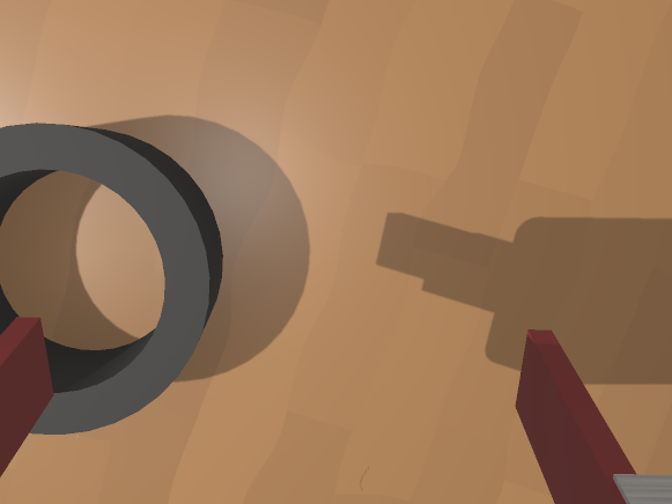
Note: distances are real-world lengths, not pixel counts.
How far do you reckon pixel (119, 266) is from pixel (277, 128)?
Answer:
3.4 inches
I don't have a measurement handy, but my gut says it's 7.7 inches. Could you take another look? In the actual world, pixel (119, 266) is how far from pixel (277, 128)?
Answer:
3.4 inches
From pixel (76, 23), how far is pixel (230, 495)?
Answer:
8.1 inches
